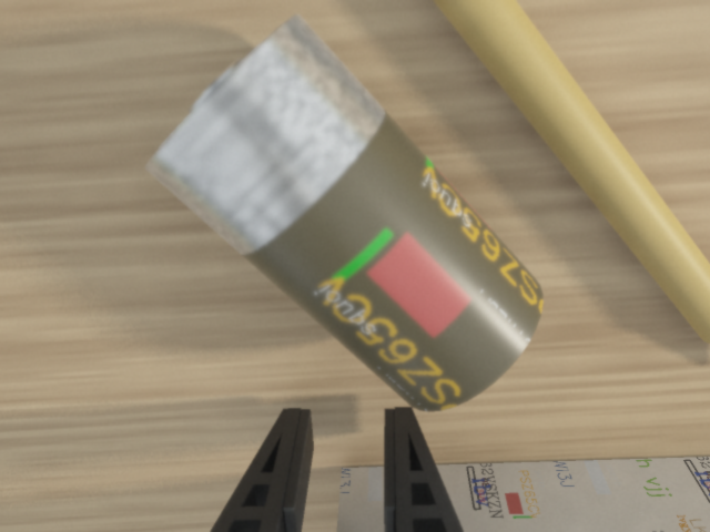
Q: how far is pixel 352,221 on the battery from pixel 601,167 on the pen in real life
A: about 4.8 cm
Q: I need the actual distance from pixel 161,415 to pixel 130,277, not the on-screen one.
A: about 3.6 cm
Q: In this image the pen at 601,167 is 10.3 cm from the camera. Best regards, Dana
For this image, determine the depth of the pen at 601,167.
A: 10.3 cm
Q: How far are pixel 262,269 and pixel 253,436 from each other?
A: about 6.6 cm
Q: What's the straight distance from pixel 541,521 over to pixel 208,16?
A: about 12.2 cm
